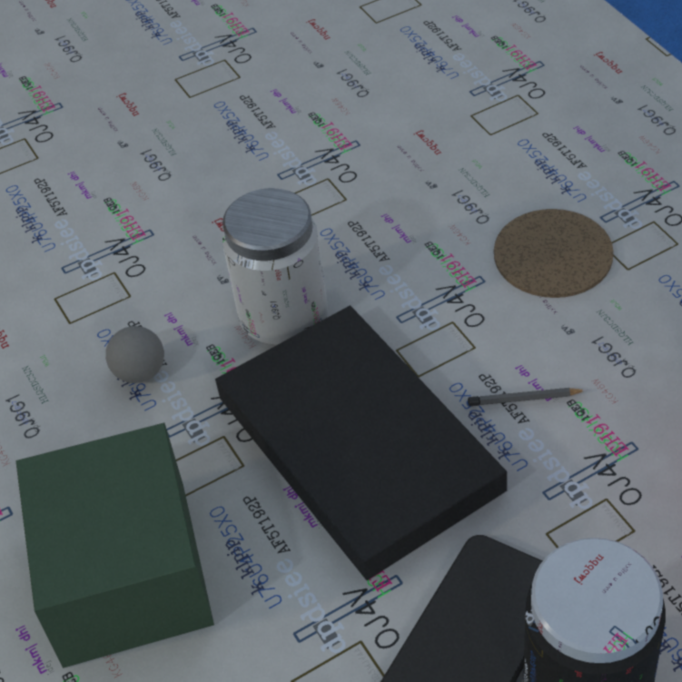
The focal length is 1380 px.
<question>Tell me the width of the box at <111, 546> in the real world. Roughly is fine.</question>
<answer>10 centimeters</answer>
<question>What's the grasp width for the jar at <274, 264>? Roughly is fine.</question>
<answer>7 centimeters</answer>
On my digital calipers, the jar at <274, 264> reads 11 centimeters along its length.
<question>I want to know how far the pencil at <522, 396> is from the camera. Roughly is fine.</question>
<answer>98 centimeters</answer>
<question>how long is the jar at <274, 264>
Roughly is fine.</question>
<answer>11 centimeters</answer>
